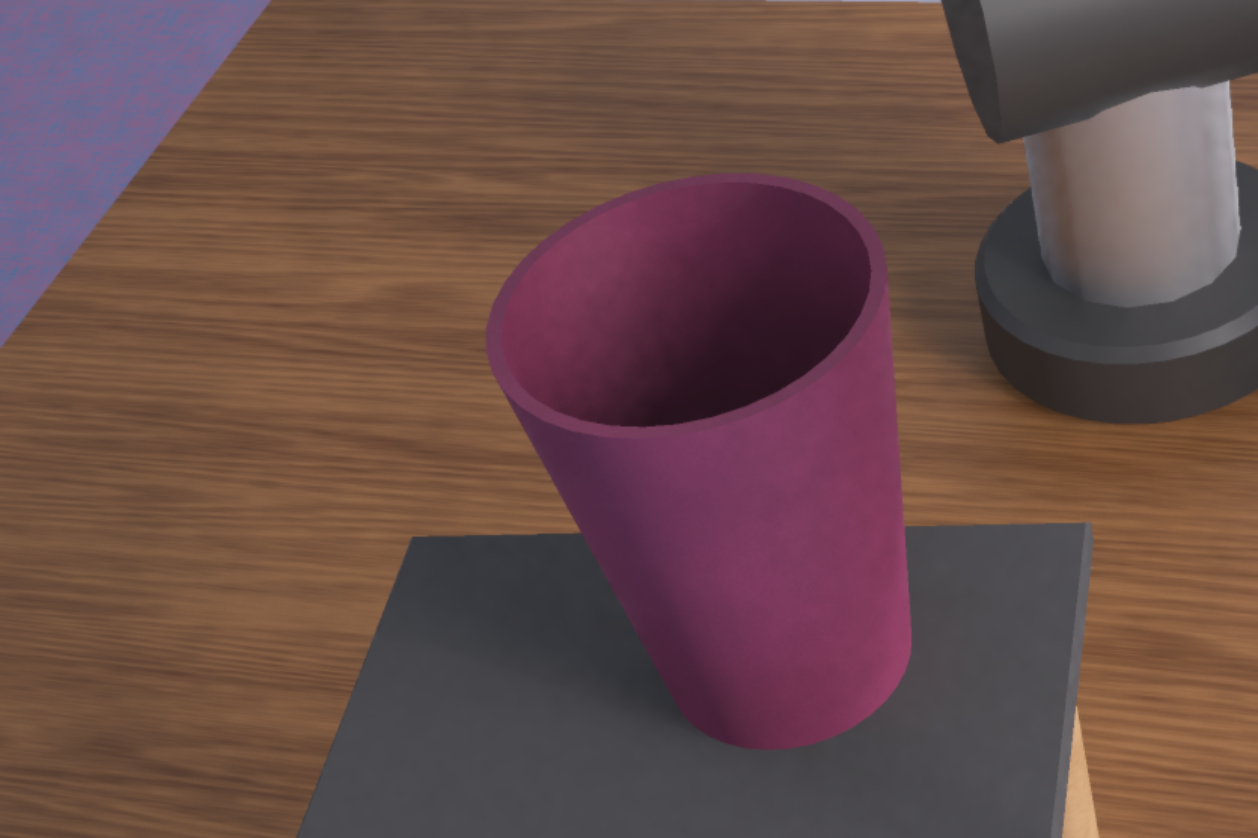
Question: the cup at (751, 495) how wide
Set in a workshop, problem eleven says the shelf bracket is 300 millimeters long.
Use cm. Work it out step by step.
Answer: Distance: about 44.5 cm
Opposite edges: (588, 542), (893, 372)
Size in the image = sqrt((893 - 588)^2 + (542 - 372)^2) = 349 px
Focal length: about 2350 px
True size = distance * size in the image / focal length = 44.5 * 349 / 2350 = 6.6 cm
